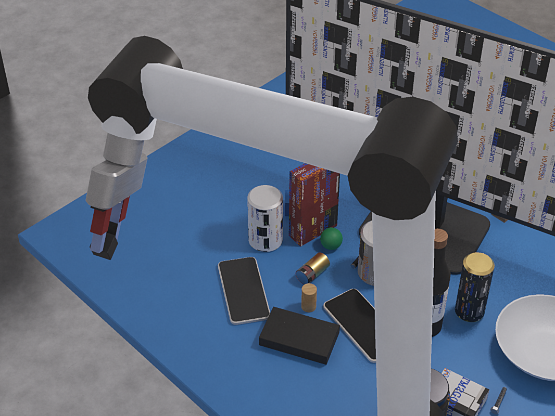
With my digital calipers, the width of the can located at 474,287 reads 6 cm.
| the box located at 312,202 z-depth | 232 cm |
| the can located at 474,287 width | 6 cm |
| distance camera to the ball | 234 cm |
